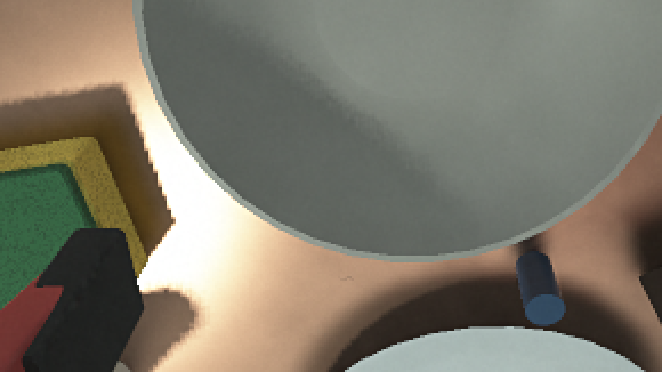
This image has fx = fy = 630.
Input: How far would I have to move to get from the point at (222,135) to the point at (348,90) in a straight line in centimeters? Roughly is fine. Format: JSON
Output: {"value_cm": 5}
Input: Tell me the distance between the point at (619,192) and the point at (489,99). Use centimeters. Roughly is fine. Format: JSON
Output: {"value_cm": 8}
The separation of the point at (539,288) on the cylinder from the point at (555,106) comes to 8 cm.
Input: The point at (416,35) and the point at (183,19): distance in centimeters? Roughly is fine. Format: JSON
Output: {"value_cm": 8}
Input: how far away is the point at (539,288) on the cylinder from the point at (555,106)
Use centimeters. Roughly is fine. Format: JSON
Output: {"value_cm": 8}
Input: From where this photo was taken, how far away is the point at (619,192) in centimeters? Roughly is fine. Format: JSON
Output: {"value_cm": 26}
